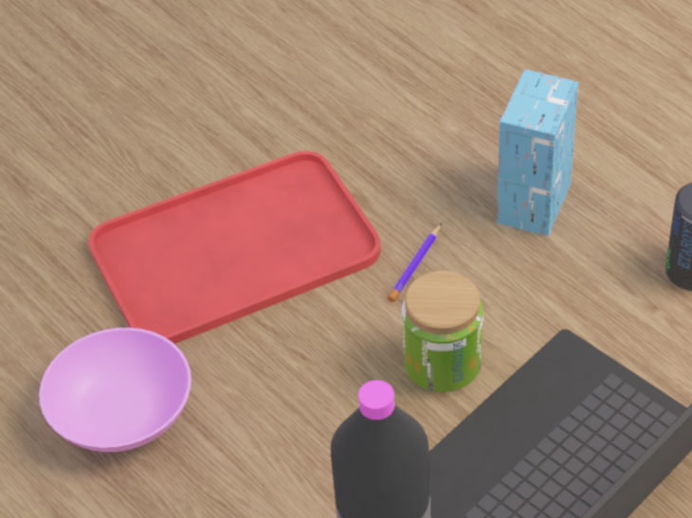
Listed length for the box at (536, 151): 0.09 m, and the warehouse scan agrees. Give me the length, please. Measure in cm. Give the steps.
Actual size ~ 9.0 cm (given)
So the length is 9.0 cm.
